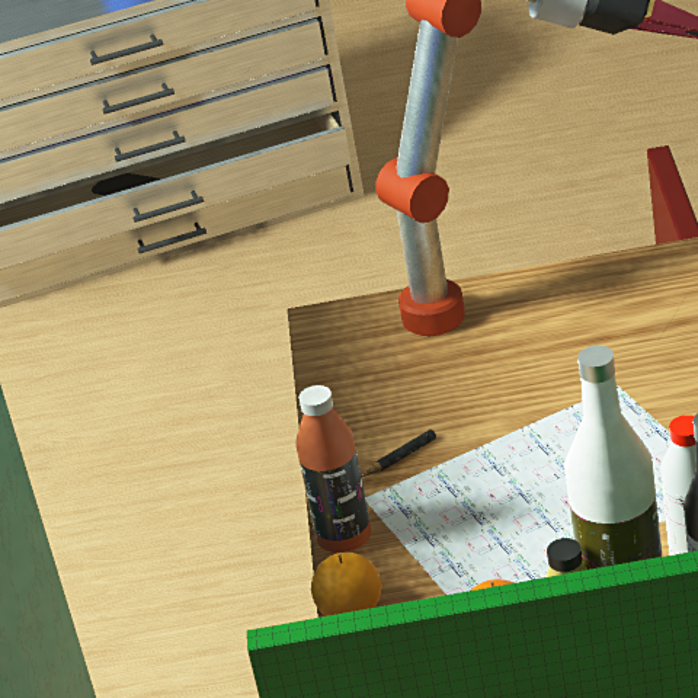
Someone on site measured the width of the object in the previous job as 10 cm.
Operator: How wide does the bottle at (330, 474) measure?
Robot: approximately 5 cm
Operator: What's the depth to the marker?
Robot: approximately 235 cm
